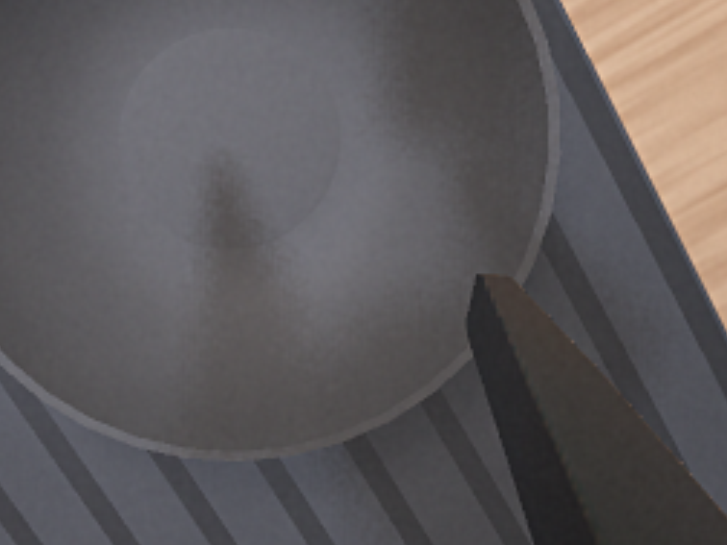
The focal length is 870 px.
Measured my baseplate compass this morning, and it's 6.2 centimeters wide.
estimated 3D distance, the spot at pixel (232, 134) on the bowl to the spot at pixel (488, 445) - 13.8 centimeters.
